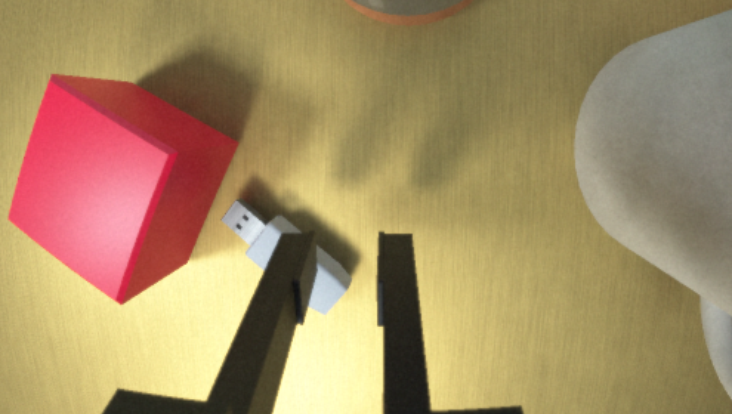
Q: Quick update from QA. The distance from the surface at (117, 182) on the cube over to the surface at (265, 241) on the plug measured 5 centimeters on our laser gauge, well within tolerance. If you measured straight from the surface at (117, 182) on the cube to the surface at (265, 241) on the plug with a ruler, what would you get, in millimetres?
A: 50 millimetres
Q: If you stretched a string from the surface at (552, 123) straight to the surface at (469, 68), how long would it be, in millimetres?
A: roughly 32 millimetres
